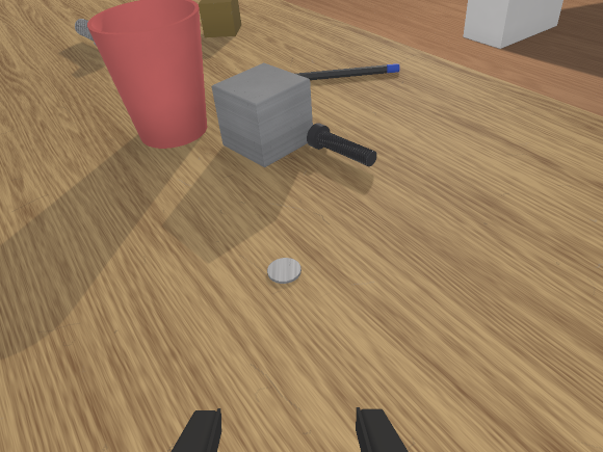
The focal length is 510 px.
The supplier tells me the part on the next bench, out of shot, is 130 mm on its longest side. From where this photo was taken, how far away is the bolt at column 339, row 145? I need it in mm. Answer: Roughly 370 mm
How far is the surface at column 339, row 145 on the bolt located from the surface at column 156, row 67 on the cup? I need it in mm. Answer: Roughly 142 mm
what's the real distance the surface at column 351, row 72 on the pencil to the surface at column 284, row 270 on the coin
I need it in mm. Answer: Roughly 266 mm
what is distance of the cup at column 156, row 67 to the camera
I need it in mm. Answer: Roughly 360 mm
